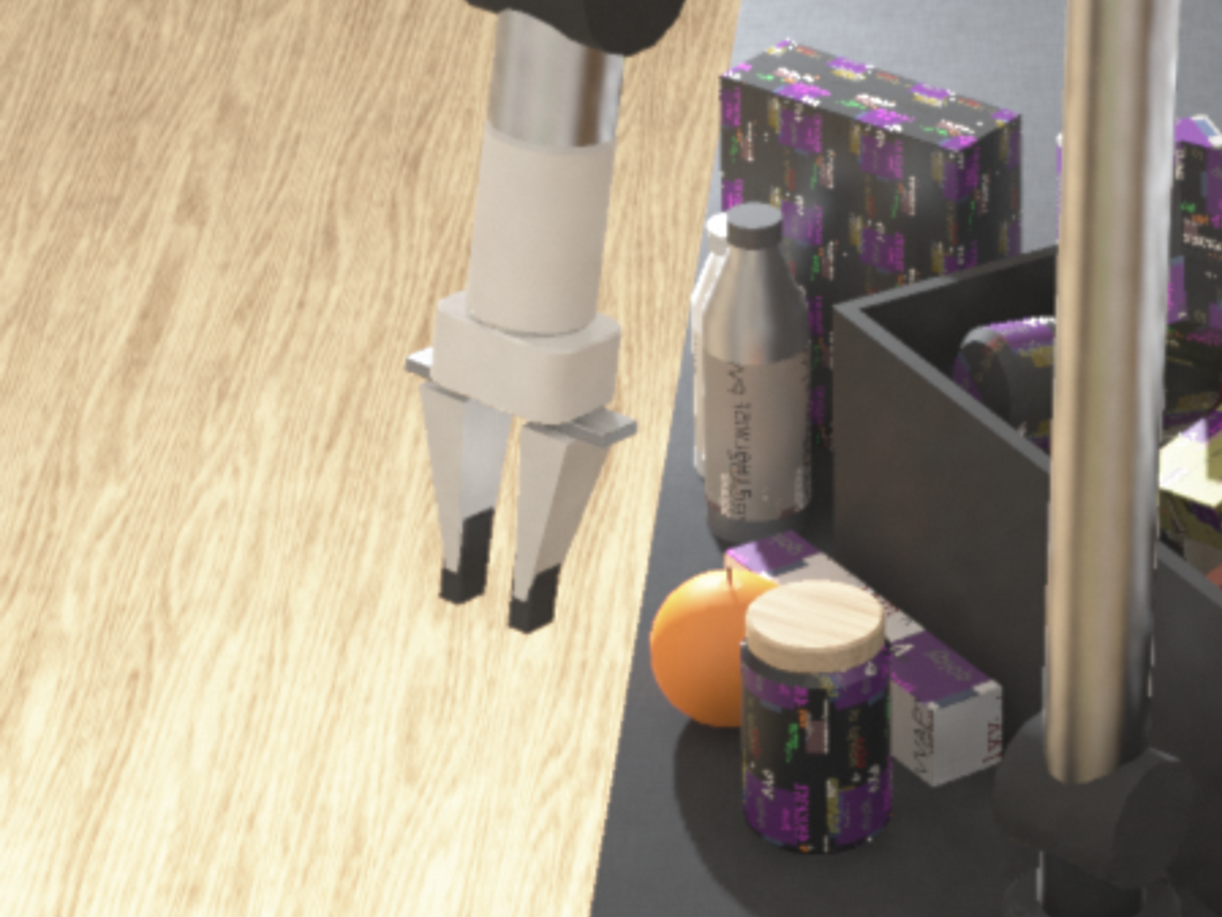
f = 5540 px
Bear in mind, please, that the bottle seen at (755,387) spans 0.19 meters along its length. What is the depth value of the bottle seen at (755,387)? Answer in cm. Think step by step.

Real size = 19.0 cm, as given
Edge pixels: (756, 205), (756, 540)
Size in pixels = 540 - 205 = 335 px
Depth = focal length × real size / size in pixels = 5540 × 19.0 / 335 = 314.2 cm
